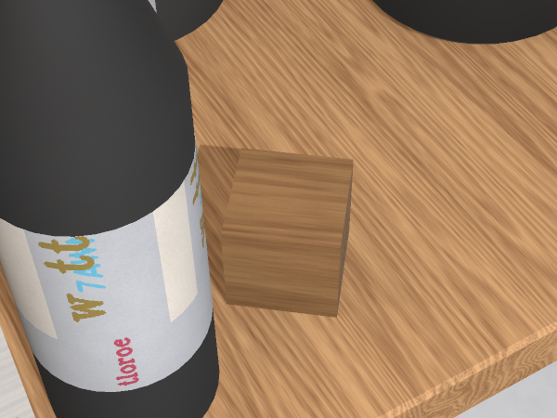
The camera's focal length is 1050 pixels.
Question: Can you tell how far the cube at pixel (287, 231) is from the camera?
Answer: Approx. 35.5 centimeters.

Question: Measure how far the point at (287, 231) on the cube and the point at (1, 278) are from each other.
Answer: Approx. 11.6 centimeters.

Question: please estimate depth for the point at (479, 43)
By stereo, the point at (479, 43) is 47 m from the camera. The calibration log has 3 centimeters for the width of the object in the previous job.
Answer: It looks closer to 47.1 centimeters, so I'd double-check that 47 m.

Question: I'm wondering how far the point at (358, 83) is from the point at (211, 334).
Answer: Approx. 16.7 centimeters.

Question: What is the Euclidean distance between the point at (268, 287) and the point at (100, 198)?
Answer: Approx. 13.2 centimeters.

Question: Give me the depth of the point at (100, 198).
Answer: Approx. 25.1 centimeters.

